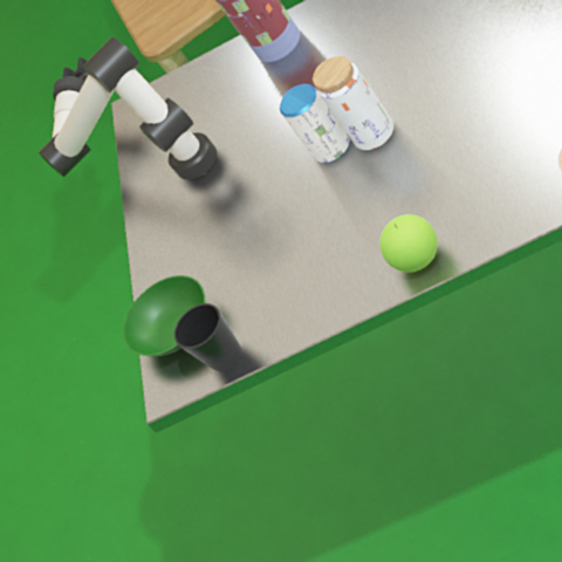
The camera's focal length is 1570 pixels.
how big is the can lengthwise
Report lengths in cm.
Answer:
13
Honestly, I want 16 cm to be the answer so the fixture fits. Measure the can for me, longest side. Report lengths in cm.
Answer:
13
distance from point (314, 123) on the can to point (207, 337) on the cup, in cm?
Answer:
37
